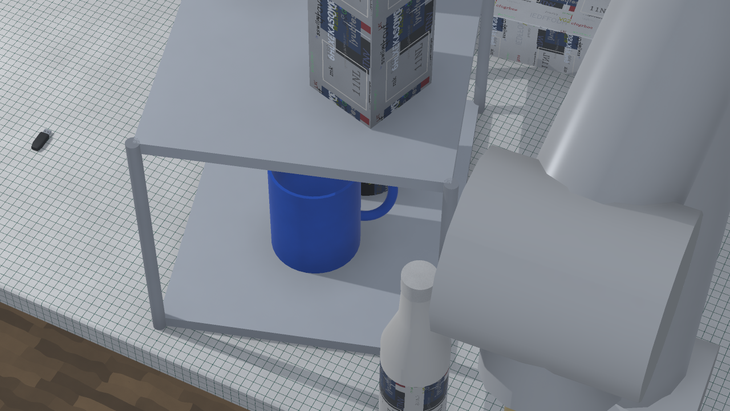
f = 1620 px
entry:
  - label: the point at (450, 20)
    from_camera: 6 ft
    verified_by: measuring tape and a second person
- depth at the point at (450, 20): 6 ft
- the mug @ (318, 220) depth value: 6 ft
